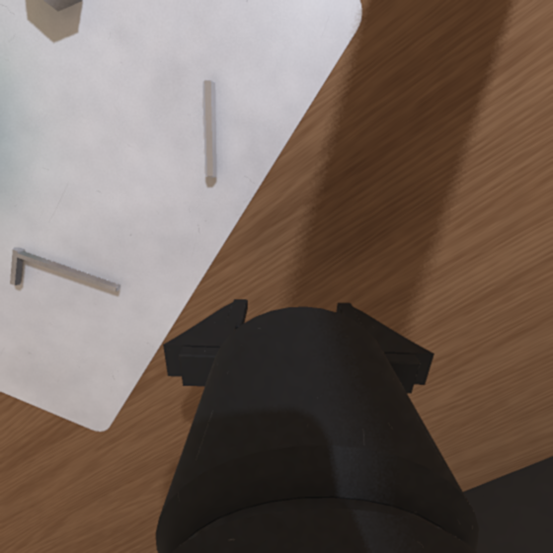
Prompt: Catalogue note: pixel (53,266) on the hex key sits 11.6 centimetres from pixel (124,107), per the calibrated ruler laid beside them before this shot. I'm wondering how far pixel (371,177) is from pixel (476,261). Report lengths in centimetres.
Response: 10

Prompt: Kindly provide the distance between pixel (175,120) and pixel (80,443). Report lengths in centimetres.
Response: 29.5

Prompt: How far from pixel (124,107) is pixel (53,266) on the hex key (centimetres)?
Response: 11.6

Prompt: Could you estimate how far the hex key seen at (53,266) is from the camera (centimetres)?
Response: 18.5

